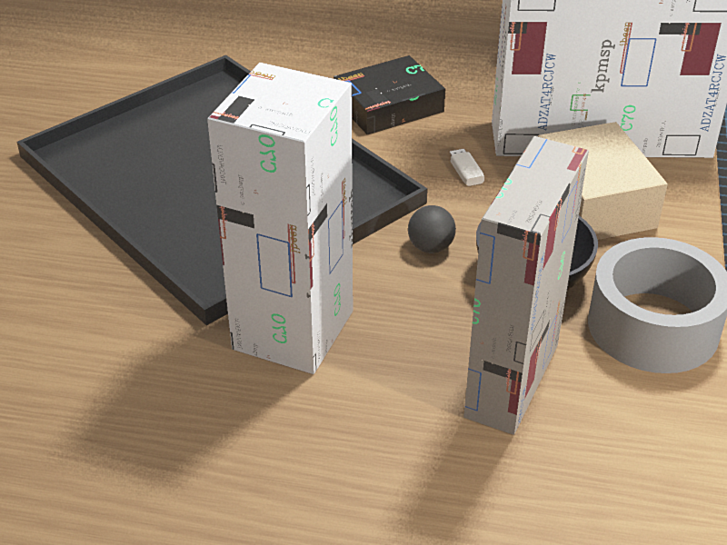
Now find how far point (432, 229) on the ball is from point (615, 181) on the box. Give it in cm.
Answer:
16
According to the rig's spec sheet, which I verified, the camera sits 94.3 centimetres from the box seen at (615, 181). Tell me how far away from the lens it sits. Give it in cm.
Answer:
94.3
